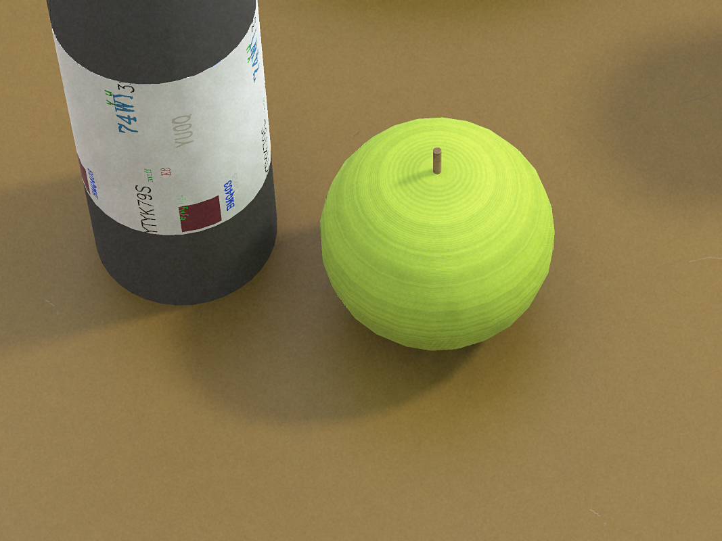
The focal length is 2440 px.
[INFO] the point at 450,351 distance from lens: 0.77 m
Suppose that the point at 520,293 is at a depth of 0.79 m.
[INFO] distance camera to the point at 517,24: 0.906 m
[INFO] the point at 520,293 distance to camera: 0.79 m
